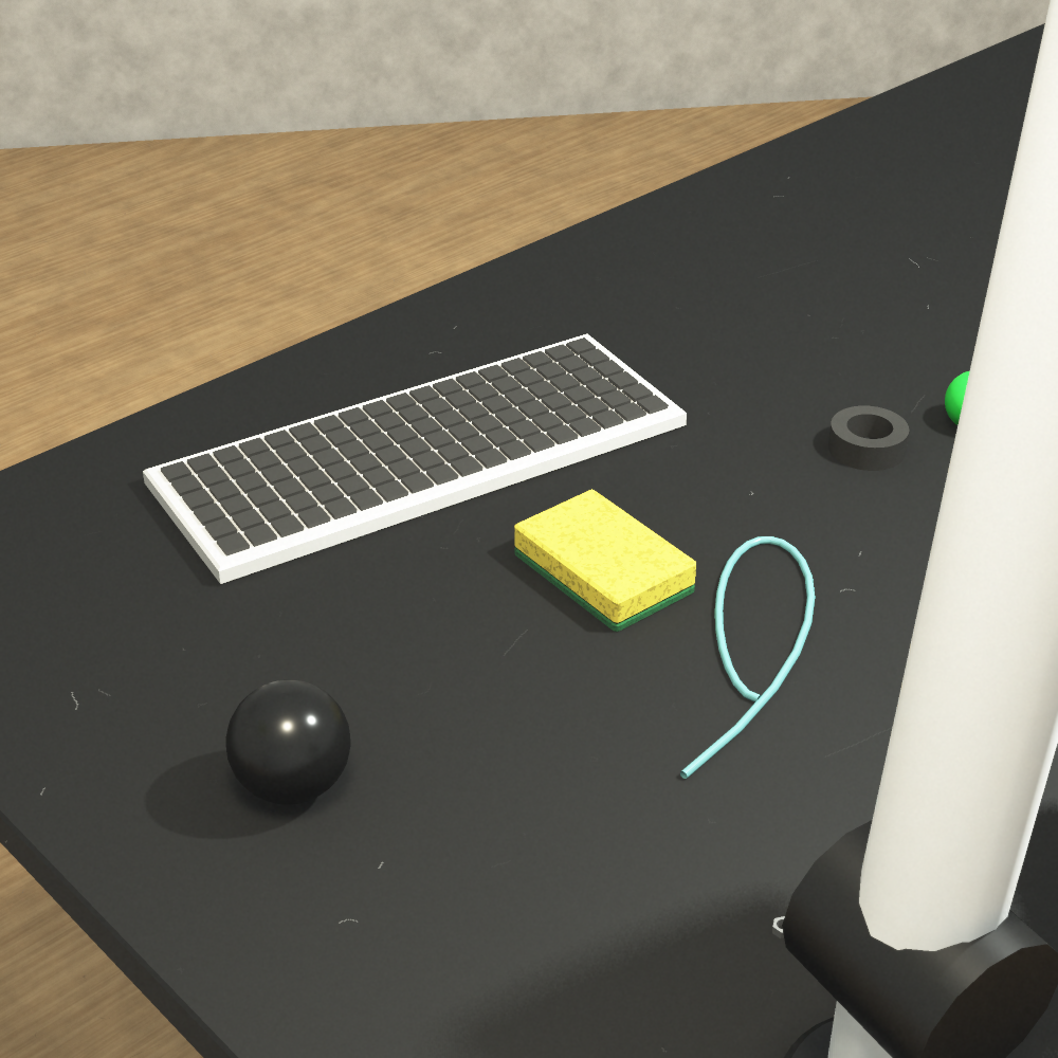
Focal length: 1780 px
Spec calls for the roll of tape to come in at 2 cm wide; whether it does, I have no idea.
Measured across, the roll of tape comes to 5 cm.
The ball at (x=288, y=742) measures 7 cm across.
